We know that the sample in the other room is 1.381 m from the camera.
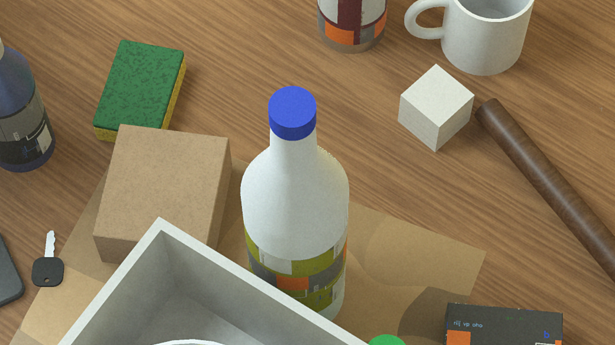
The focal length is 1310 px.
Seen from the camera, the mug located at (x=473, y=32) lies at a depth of 1.118 m.
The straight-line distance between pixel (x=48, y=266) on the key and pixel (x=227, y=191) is 0.162 m.
